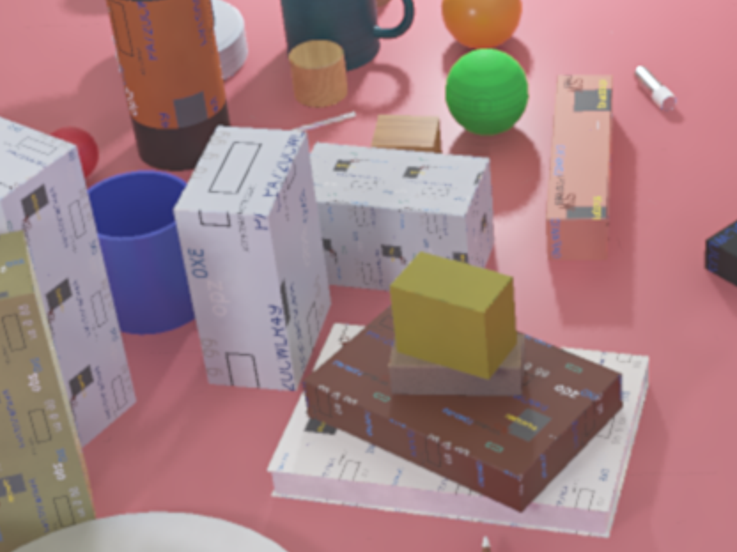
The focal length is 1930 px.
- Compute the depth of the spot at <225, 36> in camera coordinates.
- 162 cm
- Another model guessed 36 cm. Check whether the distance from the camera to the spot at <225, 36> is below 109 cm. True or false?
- false
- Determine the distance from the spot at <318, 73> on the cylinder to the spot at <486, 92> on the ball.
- 15 cm
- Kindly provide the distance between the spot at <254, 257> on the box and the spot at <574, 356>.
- 21 cm
